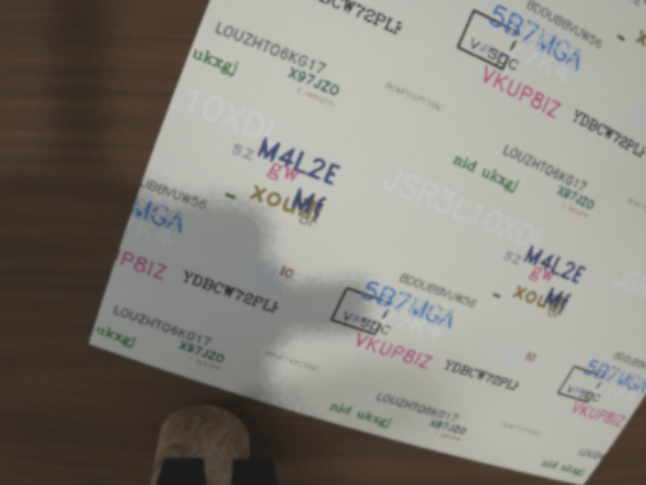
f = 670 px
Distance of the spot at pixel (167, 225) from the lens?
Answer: Estimated at 20.2 centimetres.
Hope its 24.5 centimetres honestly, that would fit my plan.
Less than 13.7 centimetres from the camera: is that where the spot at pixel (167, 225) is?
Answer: no
